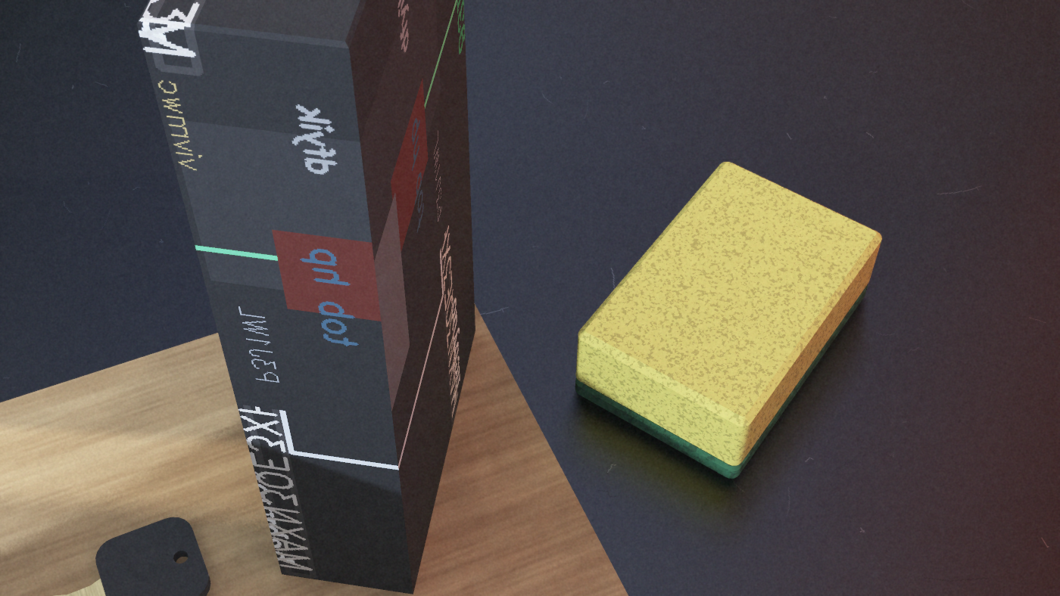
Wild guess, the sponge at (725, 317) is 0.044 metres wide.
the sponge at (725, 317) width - 0.061 metres
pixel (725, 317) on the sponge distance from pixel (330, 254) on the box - 0.166 metres
